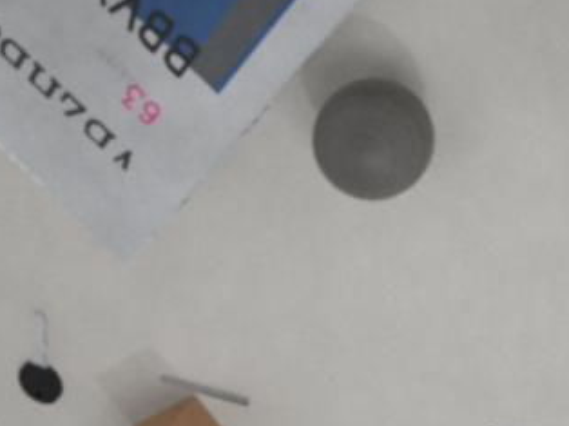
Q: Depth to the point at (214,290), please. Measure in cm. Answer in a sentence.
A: Along the camera's viewing axis, the point at (214,290) is 31.4 centimetres out.
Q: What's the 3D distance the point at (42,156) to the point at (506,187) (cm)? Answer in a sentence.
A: In the real scene, the point at (42,156) and the point at (506,187) are separated by 18.2 centimetres, point to point.
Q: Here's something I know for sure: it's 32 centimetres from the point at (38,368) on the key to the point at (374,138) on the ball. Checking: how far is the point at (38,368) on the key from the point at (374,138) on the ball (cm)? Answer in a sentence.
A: The distance from the point at (38,368) on the key to the point at (374,138) on the ball is 32 centimetres.
